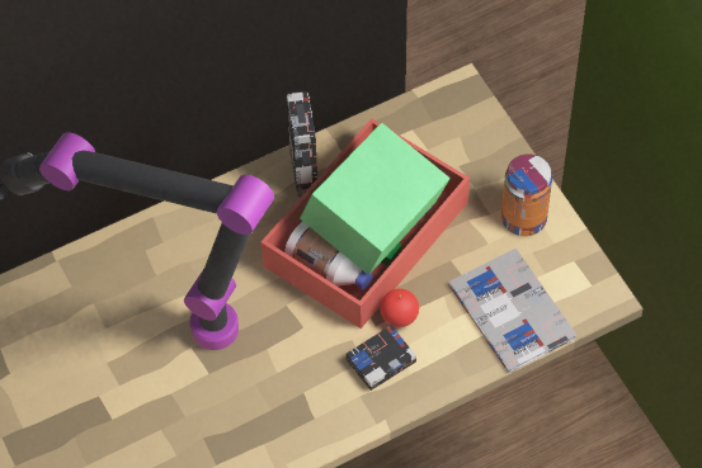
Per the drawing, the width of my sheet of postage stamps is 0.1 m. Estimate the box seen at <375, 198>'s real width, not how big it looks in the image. 0.2 m.
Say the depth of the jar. 3.5 m.
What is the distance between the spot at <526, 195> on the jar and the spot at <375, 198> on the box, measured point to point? 0.24 m.
